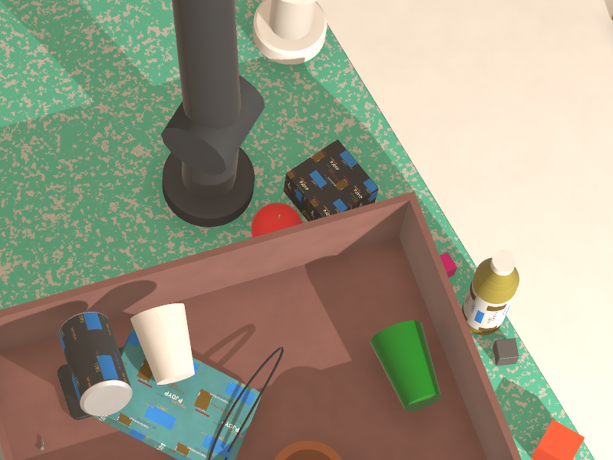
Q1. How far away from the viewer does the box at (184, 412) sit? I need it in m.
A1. 2.69

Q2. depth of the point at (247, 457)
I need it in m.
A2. 2.73

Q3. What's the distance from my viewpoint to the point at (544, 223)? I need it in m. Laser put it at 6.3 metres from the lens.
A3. 6.3

